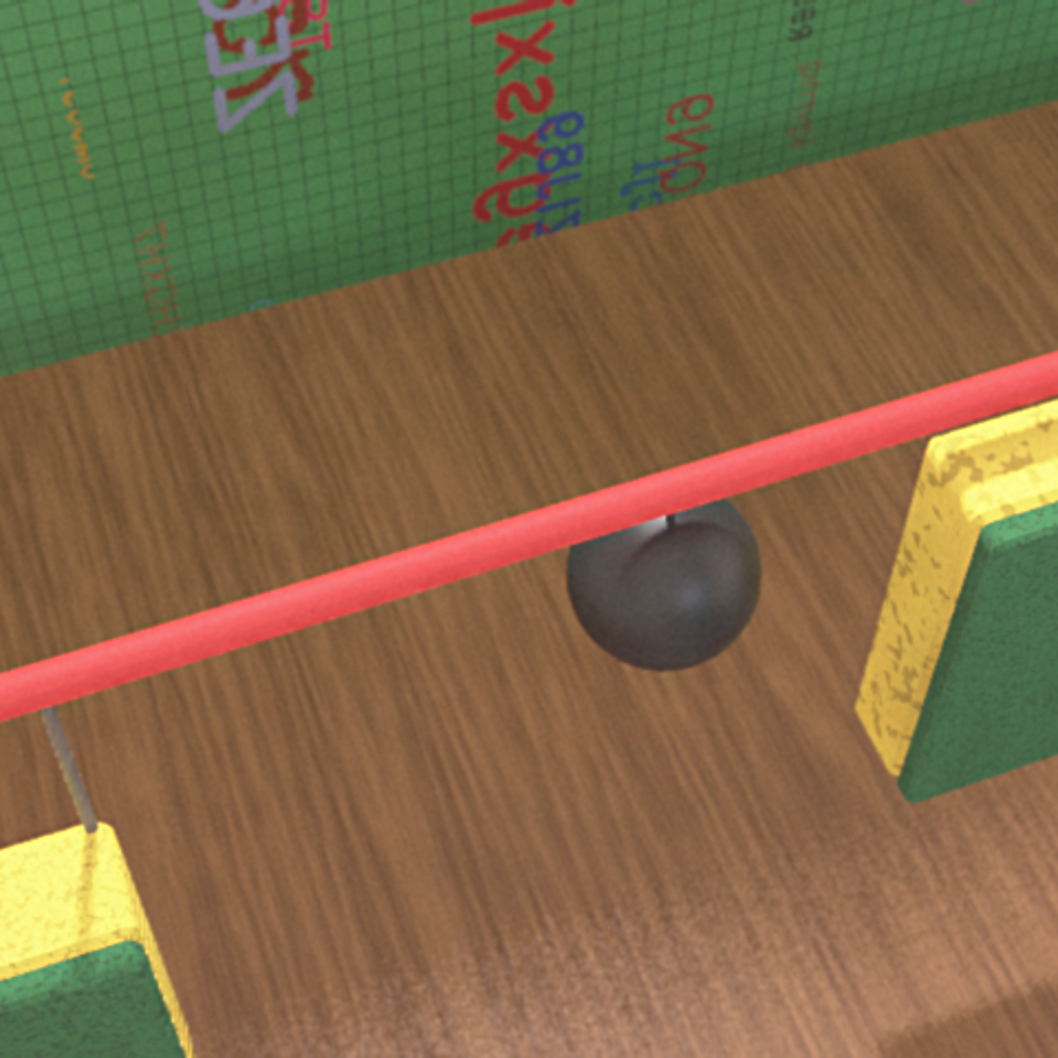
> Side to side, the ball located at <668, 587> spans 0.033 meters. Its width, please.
The ball located at <668, 587> measures 0.033 meters across.
